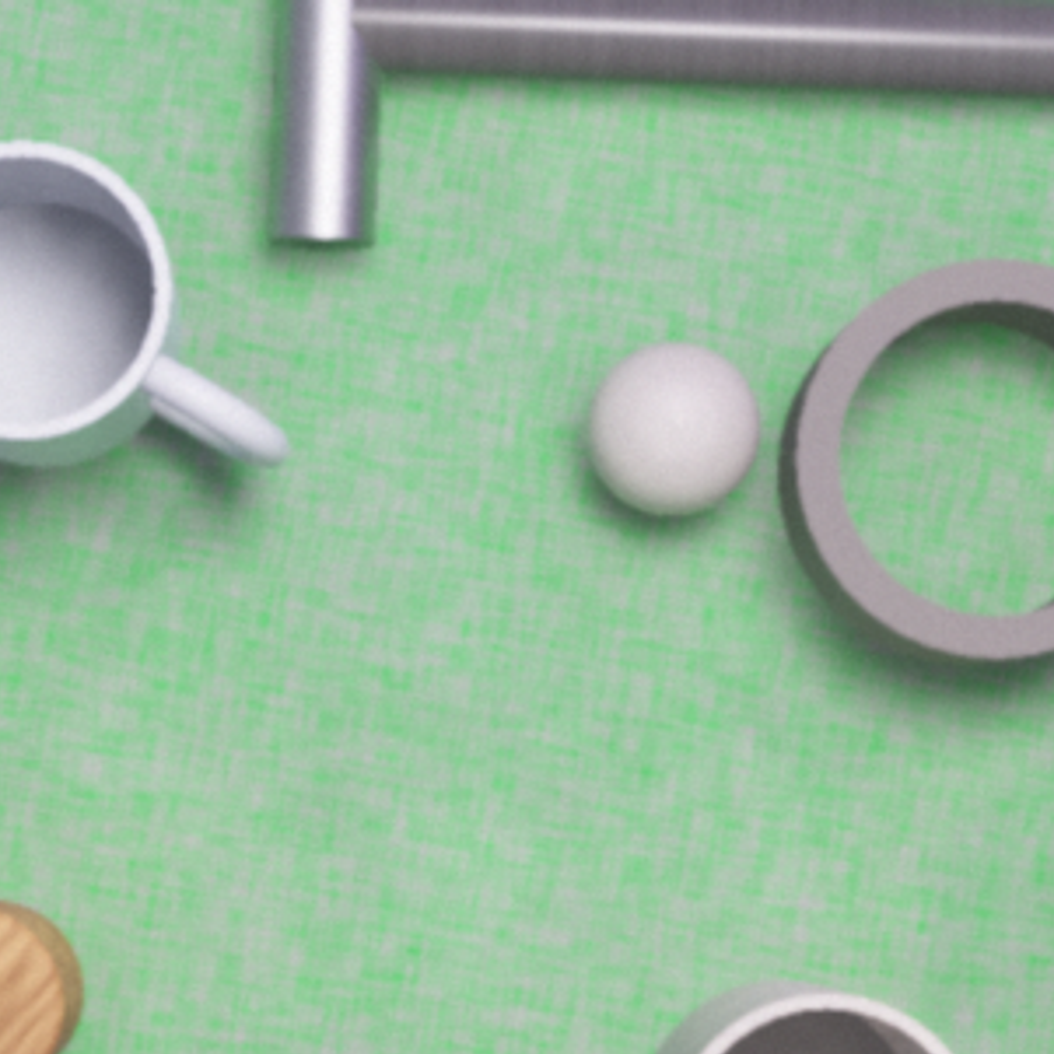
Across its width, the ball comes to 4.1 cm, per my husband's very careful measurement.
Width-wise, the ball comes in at 4.1 cm.
